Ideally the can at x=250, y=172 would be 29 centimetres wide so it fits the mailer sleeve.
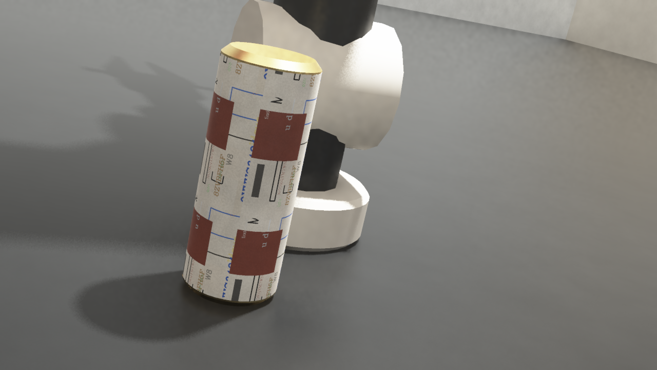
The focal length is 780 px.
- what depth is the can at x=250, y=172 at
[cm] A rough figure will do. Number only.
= 39
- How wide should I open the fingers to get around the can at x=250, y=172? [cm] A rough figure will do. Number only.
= 5
